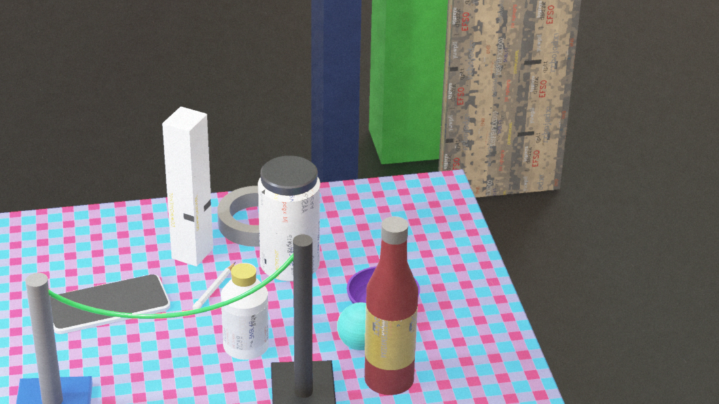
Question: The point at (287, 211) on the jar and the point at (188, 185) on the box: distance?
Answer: about 0.13 m

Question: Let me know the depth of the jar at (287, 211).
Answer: about 1.91 m

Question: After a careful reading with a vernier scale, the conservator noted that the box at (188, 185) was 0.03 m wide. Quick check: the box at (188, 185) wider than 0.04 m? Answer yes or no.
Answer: no

